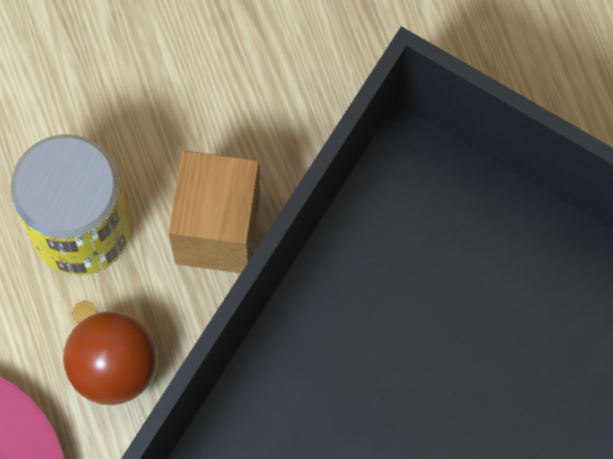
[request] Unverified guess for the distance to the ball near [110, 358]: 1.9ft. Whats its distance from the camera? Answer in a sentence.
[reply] The ball near [110, 358] is at a depth of 4.1ft.
